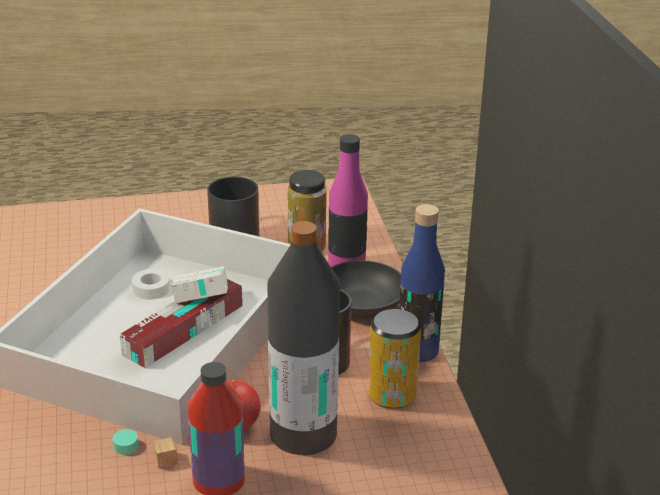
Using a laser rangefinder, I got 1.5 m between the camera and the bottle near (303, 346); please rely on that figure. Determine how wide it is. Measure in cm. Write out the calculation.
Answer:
Distance = 150.0 cm (given)
Endpoints: (268, 338), (338, 338)
Apparent size = 338 - 268 = 70 px
Focal length: about 1170 px
Real size = distance * apparent size / focal length = 150.0 * 70 / 1170 = 9.0 cm
